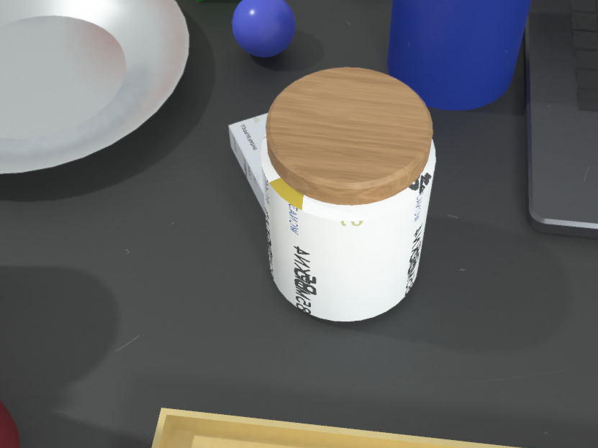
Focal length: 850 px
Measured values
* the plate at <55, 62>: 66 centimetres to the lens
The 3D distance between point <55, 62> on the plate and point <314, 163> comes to 32 centimetres.
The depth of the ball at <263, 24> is 63 centimetres.
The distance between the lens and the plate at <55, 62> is 66 centimetres.
